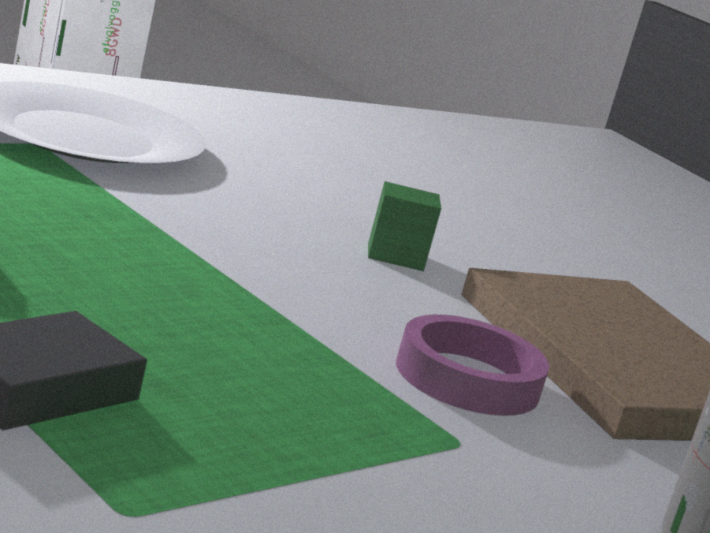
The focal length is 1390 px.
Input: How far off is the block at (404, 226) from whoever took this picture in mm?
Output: 1080 millimetres.
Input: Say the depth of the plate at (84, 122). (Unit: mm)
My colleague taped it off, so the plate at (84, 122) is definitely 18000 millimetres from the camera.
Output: That 18000 millimetres doesn't fit this picture. I'd estimate 1228 millimetres.
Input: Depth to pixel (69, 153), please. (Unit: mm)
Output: 1131 millimetres.
